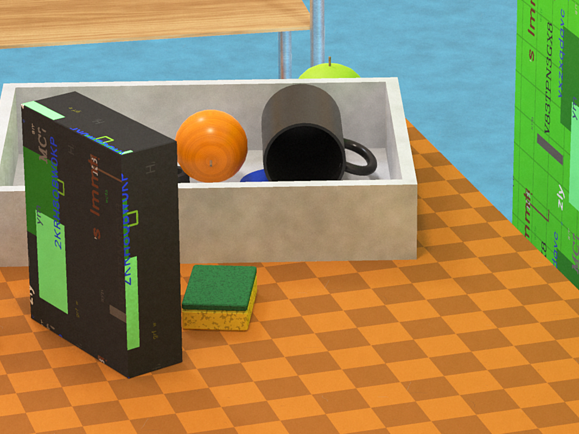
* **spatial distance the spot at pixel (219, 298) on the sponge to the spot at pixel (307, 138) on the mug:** 0.4 m
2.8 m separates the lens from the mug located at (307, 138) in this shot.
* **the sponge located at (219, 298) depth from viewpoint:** 2.44 m
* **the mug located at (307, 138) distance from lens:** 2.8 m
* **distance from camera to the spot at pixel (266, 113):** 2.77 m
